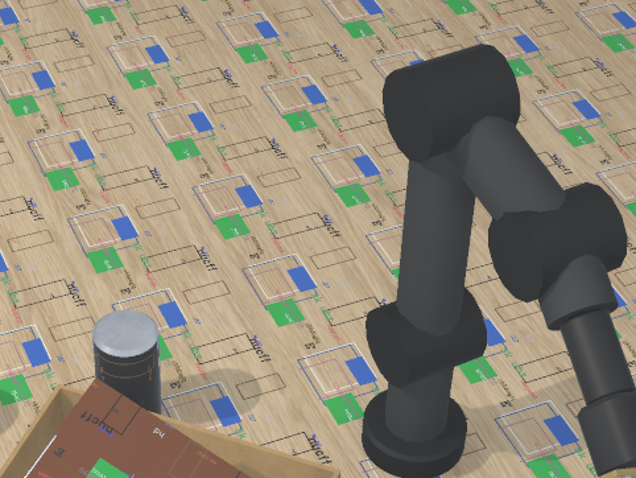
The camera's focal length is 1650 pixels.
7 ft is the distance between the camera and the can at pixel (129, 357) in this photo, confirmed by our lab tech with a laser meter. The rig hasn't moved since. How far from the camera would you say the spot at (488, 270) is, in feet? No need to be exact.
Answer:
roughly 8 ft
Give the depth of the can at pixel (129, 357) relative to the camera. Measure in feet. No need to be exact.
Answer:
7 ft
